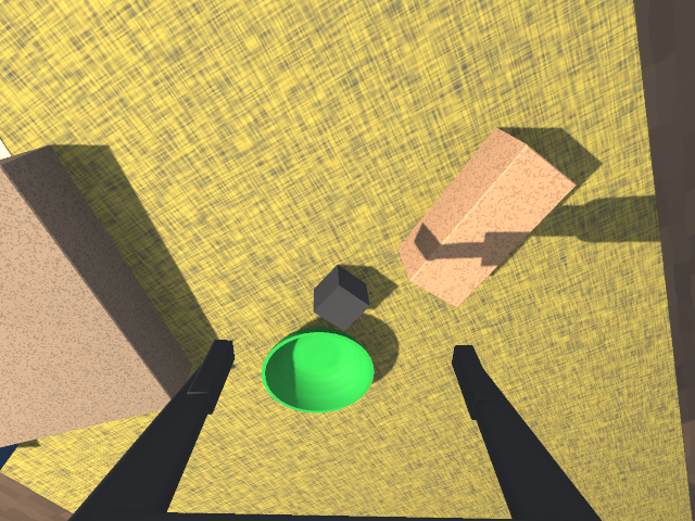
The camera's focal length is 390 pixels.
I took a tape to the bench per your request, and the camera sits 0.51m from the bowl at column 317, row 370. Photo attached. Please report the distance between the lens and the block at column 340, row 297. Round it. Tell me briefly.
The depth is 0.41m.
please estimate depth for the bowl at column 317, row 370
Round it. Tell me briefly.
0.51m.
